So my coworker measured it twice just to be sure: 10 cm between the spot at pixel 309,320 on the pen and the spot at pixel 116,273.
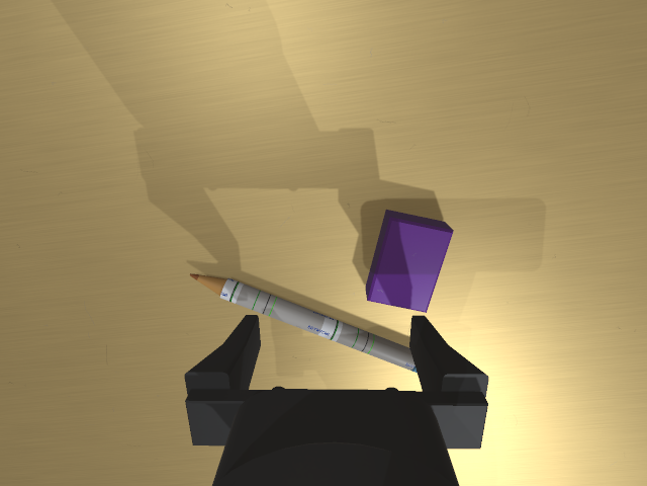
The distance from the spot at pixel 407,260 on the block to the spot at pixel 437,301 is 3.7 cm.
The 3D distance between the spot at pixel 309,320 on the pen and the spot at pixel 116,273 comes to 10 cm.
